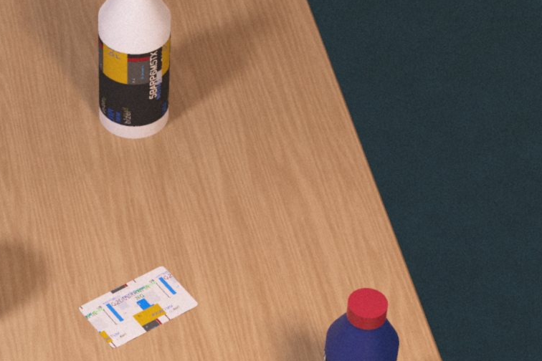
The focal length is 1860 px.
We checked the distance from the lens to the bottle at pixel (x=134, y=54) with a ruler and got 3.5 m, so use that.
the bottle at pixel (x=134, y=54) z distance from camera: 3.5 m
